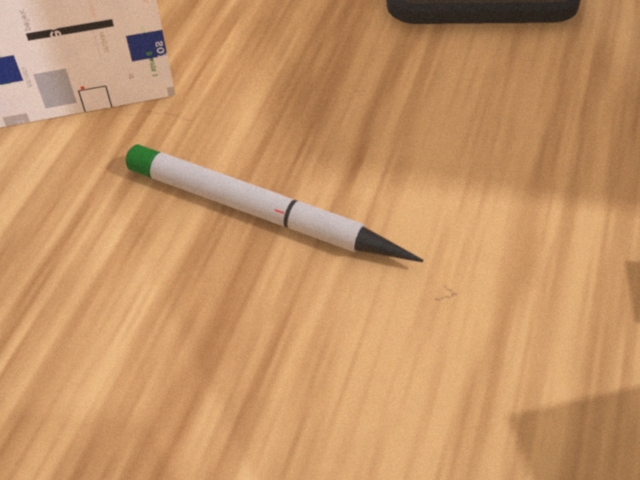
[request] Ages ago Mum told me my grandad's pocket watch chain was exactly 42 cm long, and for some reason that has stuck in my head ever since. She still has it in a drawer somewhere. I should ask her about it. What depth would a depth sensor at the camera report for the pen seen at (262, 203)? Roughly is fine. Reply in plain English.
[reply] 24 cm or so.
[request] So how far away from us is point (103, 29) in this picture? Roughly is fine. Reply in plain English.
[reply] It's 26 cm away.
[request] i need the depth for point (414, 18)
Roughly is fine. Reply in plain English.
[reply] Around 30 cm.
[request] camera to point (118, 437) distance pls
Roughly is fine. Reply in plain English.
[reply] About 21 cm.
